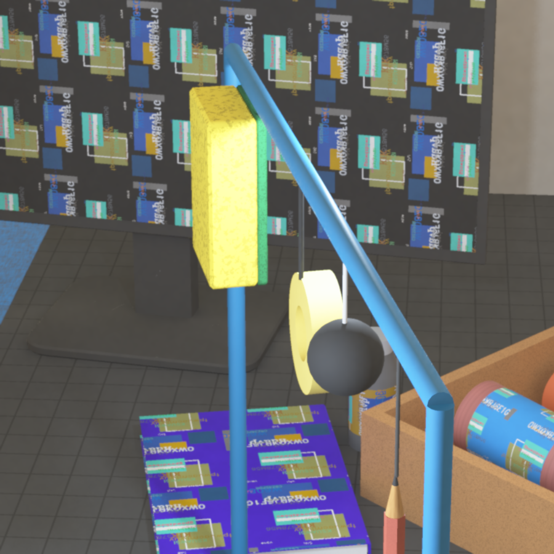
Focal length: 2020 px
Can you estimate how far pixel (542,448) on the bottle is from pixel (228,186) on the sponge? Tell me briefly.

I get 16.4 inches.

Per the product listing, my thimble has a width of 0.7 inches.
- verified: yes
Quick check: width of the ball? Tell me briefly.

I'd say 1.5 inches.

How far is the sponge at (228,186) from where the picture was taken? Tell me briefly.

It's 47.9 inches away.

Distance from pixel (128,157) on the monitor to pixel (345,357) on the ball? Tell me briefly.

Estimated: 33.9 inches.

